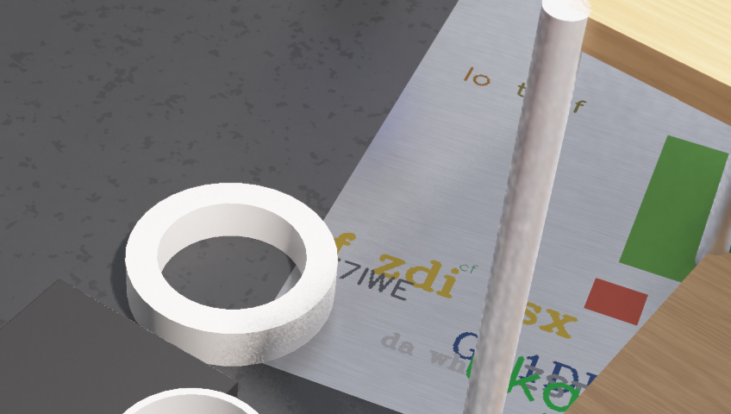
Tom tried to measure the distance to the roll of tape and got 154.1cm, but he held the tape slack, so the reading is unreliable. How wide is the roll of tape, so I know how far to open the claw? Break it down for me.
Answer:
Depth ≈ 75.8 cm
Edges: (126, 274), (335, 274)
Apparent size = 335 - 126 = 209 px
Focal length ≈ 1510 px
Real size = depth * apparent size / focal length = 75.8 * 209 / 1510 = 10.5 cm
